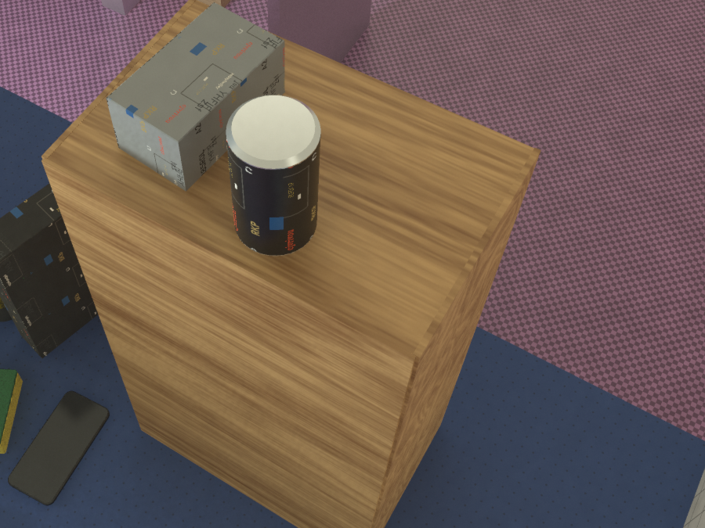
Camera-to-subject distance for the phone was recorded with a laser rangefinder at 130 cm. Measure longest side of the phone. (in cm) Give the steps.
Distance from the camera: about 130.0 cm, as given
Edge pixels: (27, 494), (90, 400)
Span in pixels = sqrt((90 - 27)^2 + (494 - 400)^2) = 113 px
Focal length: about 930 px
Physical span = distance from the camera * span in pixels / focal length = 130.0 * 113 / 930 = 15.8 cm
